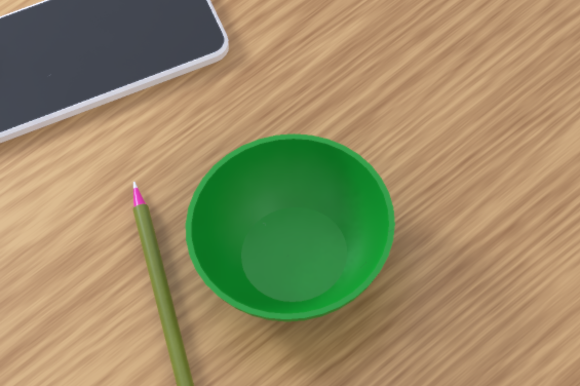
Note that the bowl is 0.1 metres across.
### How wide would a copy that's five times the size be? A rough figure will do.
0.5 metres

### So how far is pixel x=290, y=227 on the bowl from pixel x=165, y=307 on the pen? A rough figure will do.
approximately 0.07 metres

